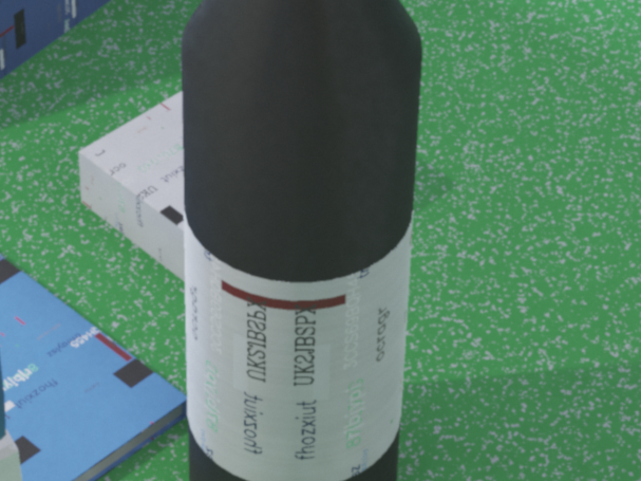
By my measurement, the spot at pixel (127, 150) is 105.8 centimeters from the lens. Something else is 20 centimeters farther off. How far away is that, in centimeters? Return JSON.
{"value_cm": 125.8}
